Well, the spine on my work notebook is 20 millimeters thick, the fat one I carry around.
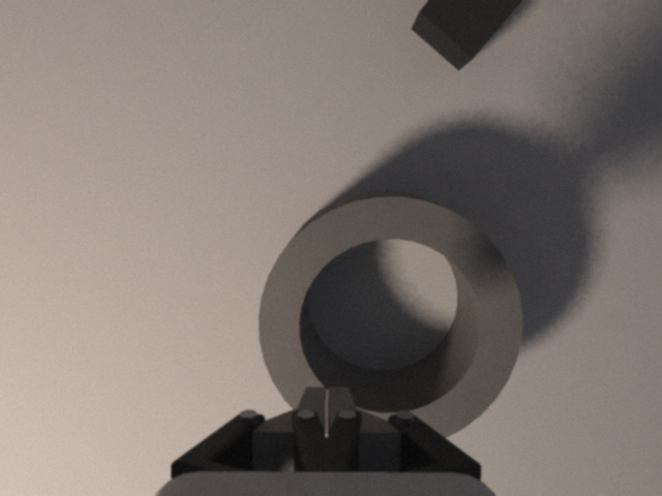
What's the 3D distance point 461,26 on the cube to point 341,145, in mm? 75 millimeters.
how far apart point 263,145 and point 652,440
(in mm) 252 millimeters.
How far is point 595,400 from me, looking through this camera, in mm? 275 millimeters.
